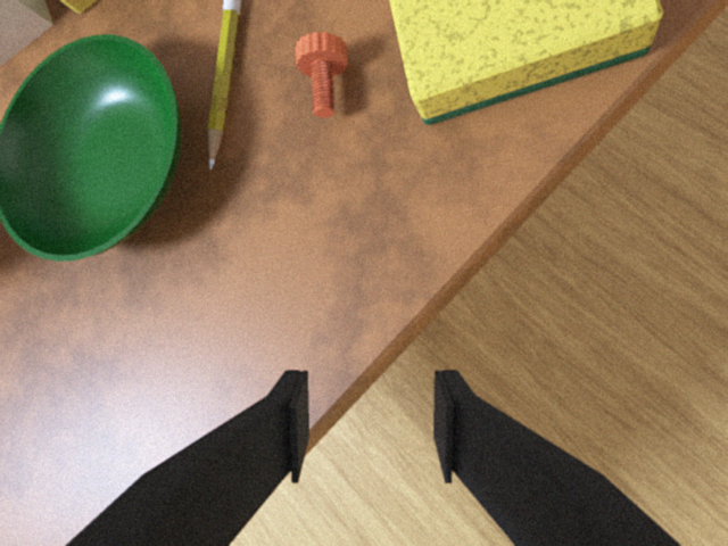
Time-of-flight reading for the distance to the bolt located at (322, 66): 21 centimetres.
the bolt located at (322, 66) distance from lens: 21 centimetres
